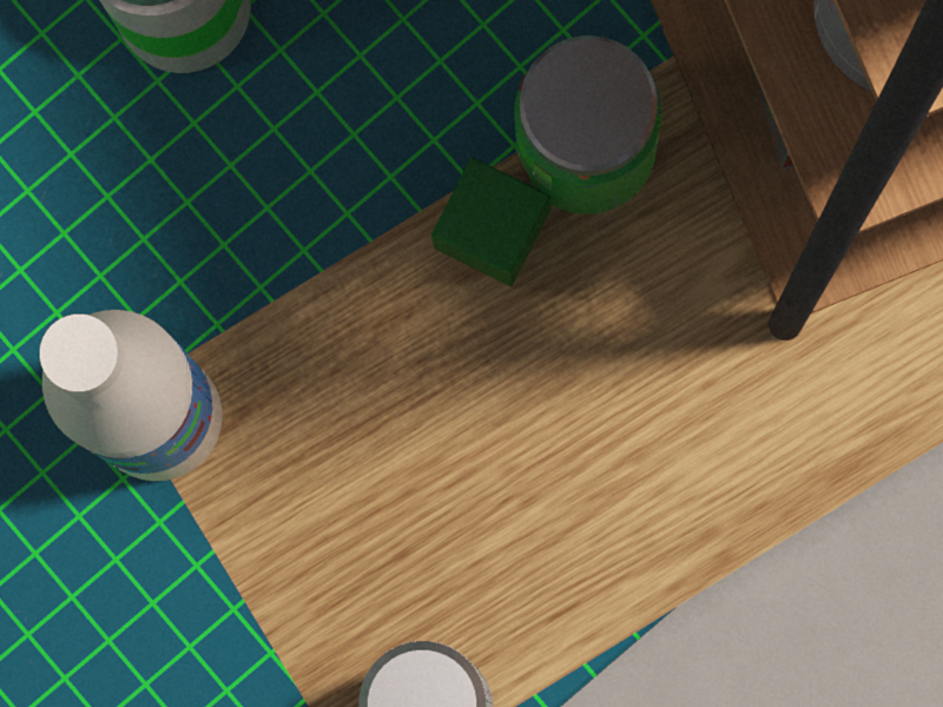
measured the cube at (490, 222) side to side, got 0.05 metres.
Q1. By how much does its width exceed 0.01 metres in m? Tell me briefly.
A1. That would be 0.04 metres.

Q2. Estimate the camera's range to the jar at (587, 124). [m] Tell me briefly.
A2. It's 1.52 metres away.

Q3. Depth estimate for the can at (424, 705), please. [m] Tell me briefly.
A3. The camera is 1.46 metres from the can at (424, 705).

